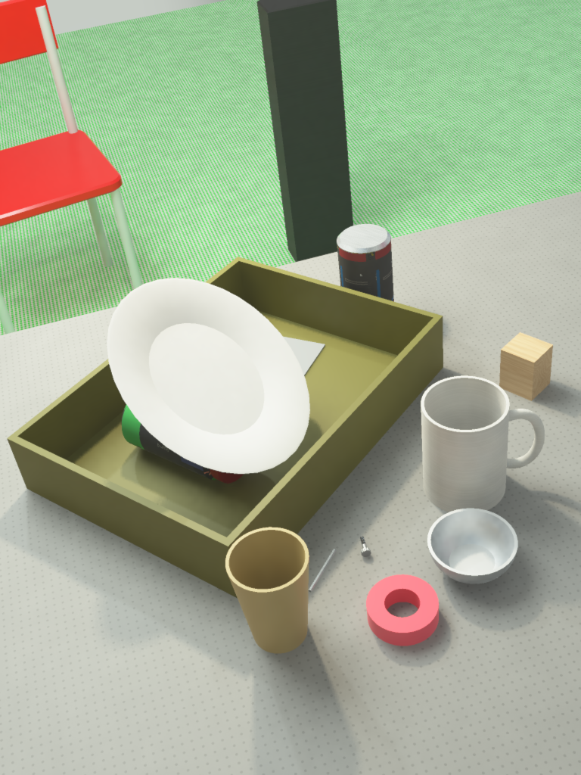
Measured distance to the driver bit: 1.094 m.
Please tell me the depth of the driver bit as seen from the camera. 1.094 m.
